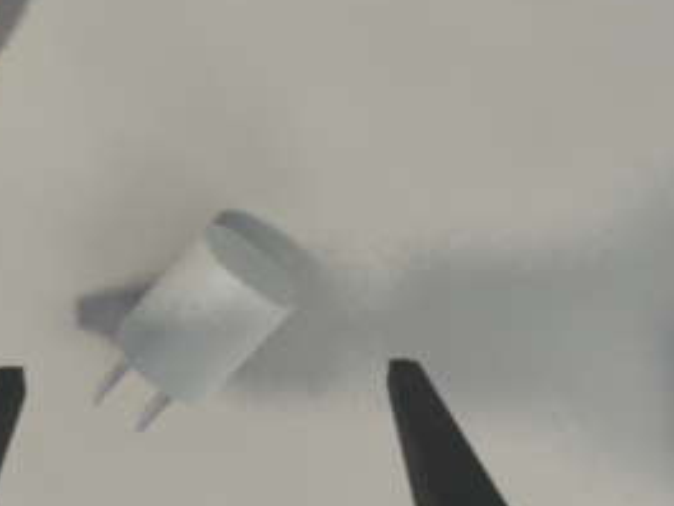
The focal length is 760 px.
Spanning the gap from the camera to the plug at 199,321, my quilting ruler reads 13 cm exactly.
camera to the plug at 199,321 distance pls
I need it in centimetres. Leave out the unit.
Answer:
13
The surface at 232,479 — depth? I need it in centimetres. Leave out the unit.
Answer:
16.8
